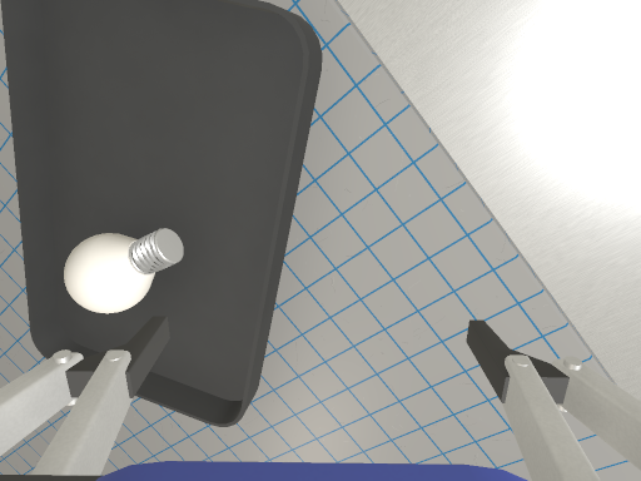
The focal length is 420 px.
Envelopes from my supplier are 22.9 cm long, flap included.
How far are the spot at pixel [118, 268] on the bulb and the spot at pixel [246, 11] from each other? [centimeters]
18 cm
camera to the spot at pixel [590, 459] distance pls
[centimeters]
29.9 cm
